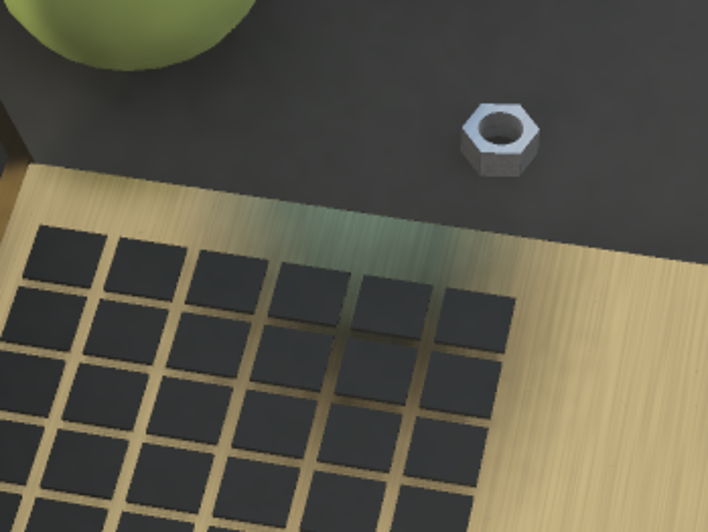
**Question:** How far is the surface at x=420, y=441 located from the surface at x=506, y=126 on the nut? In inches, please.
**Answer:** 4.2in.

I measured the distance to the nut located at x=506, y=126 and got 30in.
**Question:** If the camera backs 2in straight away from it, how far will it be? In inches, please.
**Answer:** 32in.

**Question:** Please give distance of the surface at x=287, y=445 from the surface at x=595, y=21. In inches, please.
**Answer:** 6.3in.

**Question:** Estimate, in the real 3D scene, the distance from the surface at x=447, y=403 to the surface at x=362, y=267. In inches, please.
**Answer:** 1.7in.

